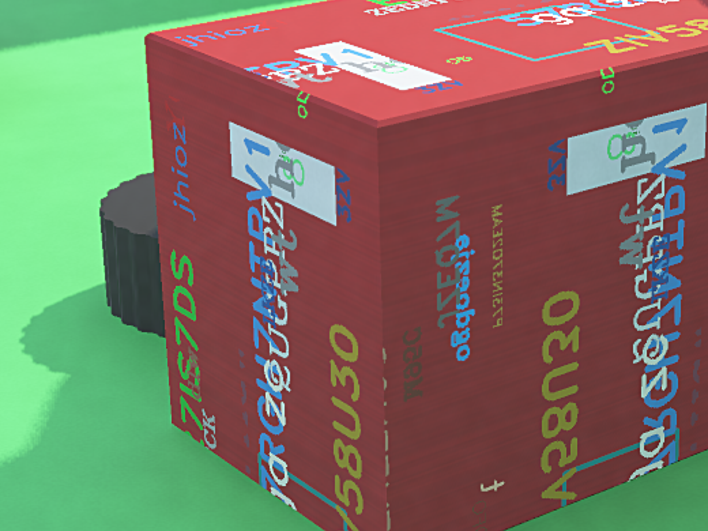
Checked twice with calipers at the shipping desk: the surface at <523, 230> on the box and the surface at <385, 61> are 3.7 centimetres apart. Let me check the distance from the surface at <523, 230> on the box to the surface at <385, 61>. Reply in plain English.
You said it's 3.7 centimetres.
